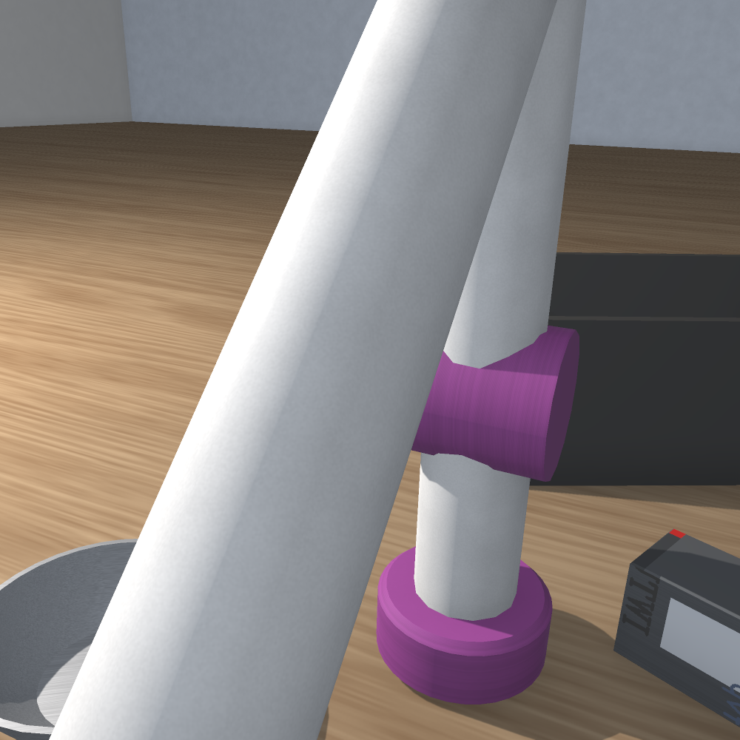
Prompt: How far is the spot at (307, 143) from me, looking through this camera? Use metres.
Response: 3.347 m

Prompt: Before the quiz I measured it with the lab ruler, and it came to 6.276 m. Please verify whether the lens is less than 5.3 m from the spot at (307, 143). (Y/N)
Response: N

